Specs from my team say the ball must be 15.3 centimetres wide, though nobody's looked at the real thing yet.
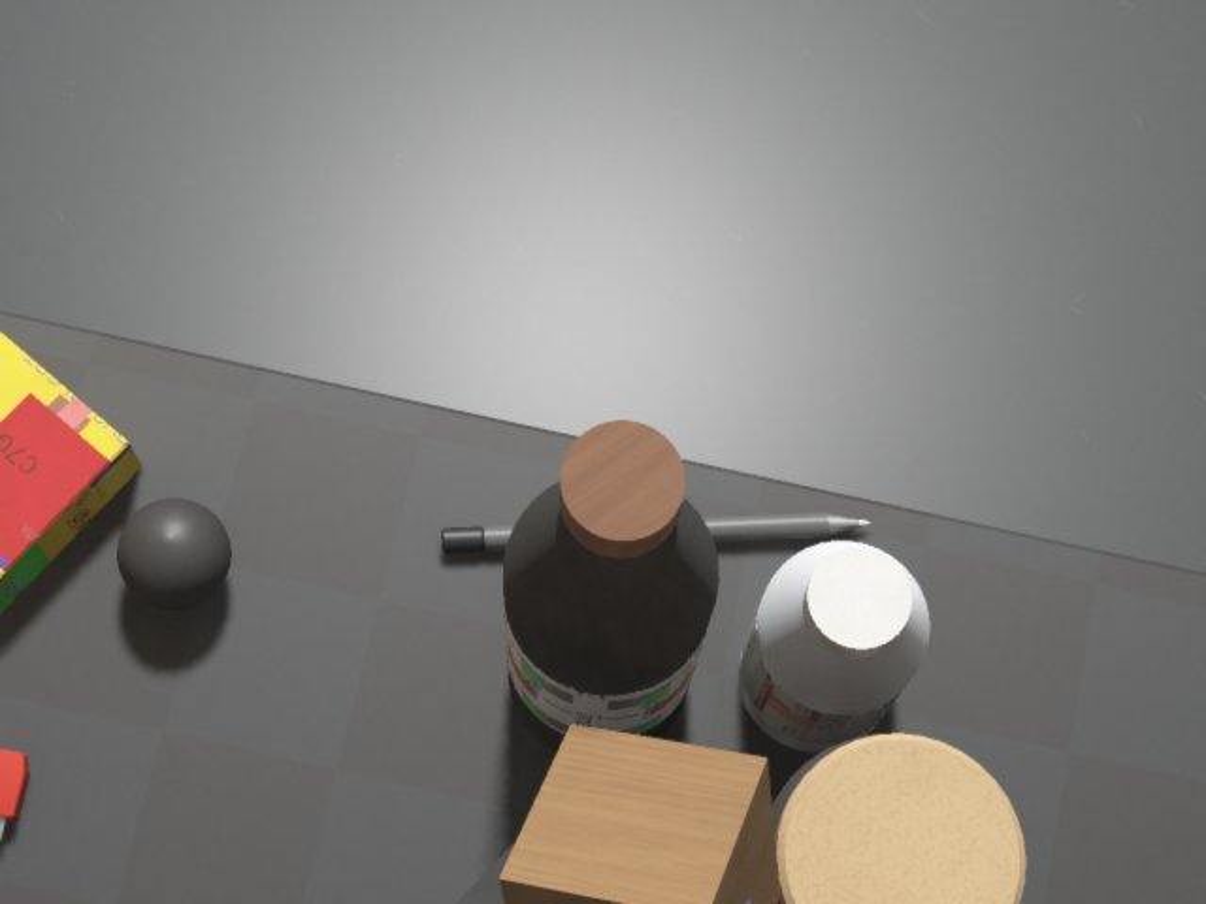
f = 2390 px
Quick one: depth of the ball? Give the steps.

Actual size: about 3.6 cm
Opposite edges: (117, 553), (230, 553)
Size in the image = 230 - 117 = 113 px
Distance from the camera = focal length * actual size / size in the image = 2390 * 3.6 / 113 = 76.1 cm
